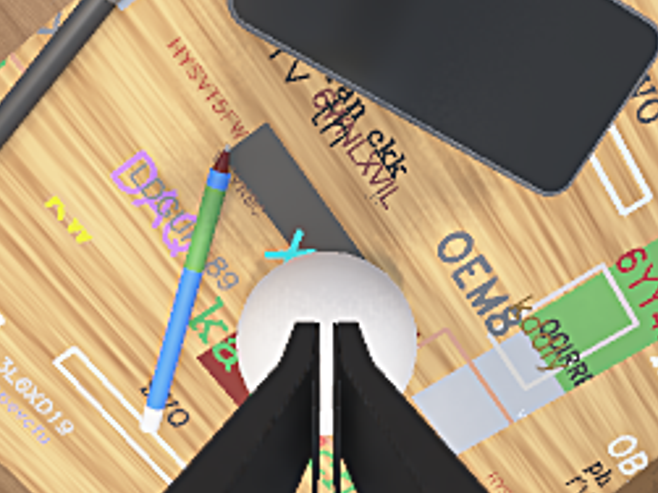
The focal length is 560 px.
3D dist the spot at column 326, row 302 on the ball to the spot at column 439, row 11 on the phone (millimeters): 110
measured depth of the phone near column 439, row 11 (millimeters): 201
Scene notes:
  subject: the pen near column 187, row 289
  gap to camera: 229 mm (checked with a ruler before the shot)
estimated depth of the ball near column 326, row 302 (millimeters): 180
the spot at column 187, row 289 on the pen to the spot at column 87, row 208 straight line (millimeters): 52
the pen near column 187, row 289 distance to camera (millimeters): 229
